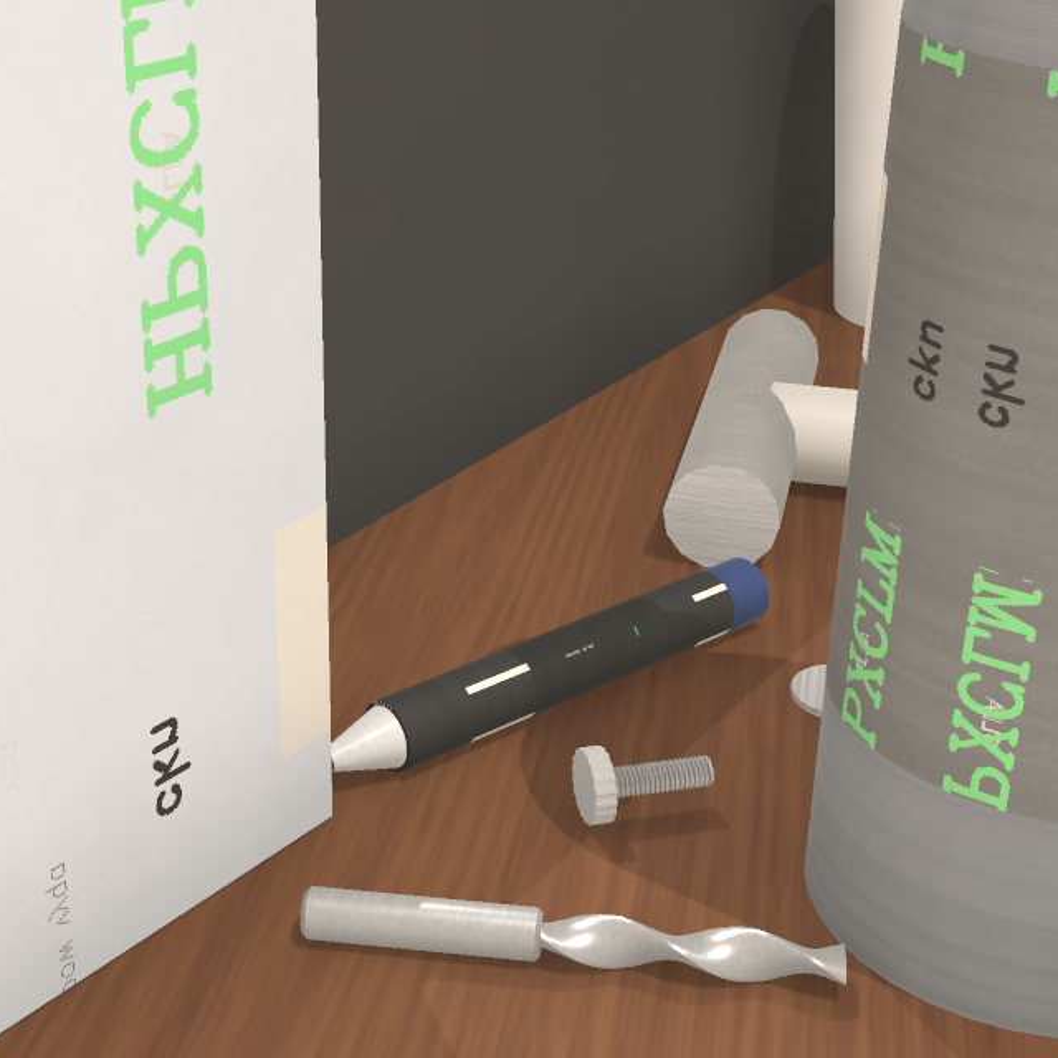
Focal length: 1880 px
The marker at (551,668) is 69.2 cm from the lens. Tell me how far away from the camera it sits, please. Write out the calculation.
Depth = 69.2 cm (as stated)
Answer: 69.2 cm
